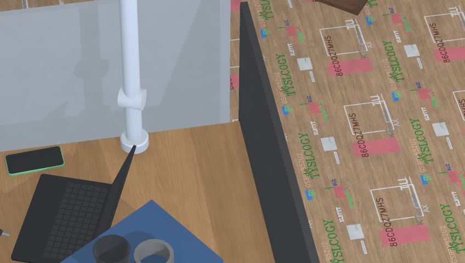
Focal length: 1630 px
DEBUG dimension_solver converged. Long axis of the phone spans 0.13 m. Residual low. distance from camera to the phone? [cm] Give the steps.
Actual span = 13.0 cm, as given
Edges: (6, 166), (62, 155)
Apparent span = √((62 − 6)² + (166 − 155)²) = 57 px
Depth = focal length × actual span / apparent span = 1630 × 13.0 / 57 = 371.8 cm
